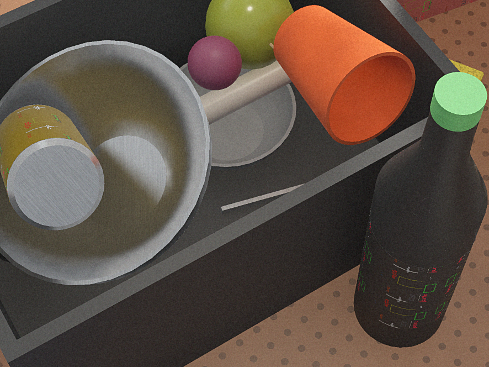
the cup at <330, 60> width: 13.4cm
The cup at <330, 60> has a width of 13.4cm.
